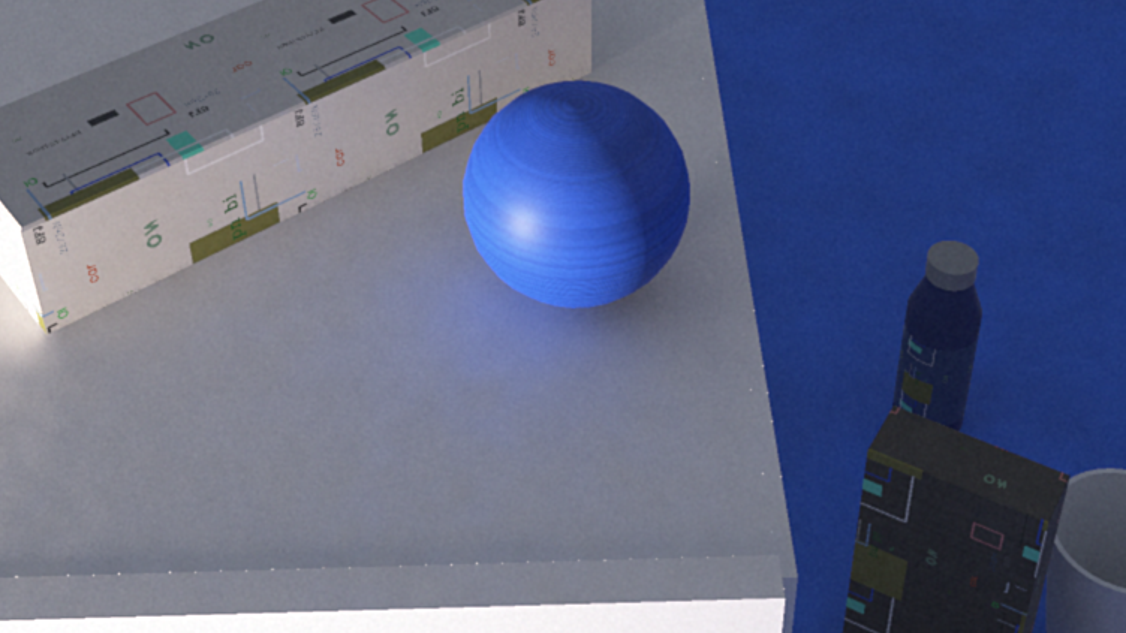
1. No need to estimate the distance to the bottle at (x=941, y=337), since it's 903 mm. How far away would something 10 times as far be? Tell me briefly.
It works out to 9030 mm.
